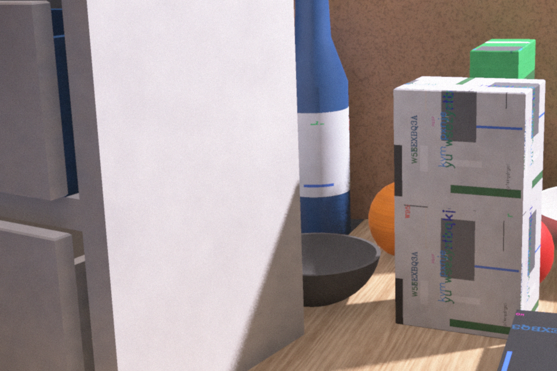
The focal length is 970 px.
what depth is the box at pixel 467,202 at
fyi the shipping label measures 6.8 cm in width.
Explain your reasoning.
Real size ≈ 10.0 cm
Opposite edges: (394, 206), (541, 210)
Size in pixels = √((541 − 394)² + (210 − 206)²) = 147 px
Distance = focal length × real size ÷ size in pixels = 970 × 10.0 ÷ 147 = 66.0 cm
